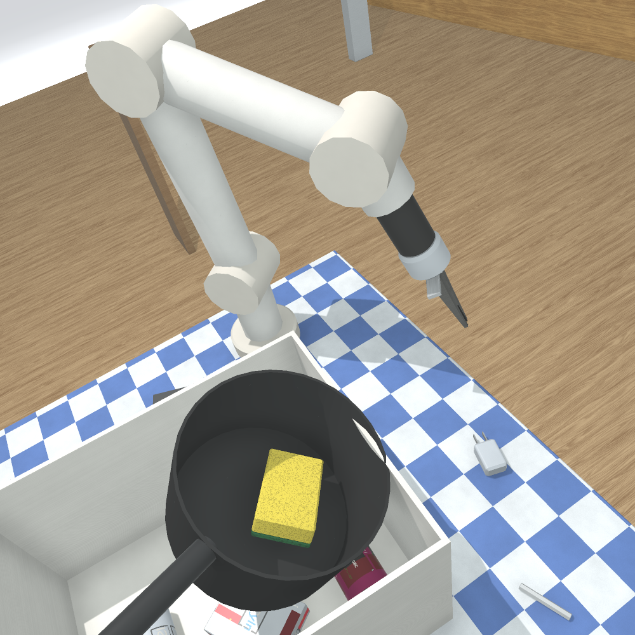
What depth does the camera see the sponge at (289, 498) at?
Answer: 564 millimeters
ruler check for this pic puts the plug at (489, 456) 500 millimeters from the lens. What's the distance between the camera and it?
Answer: 500 millimeters
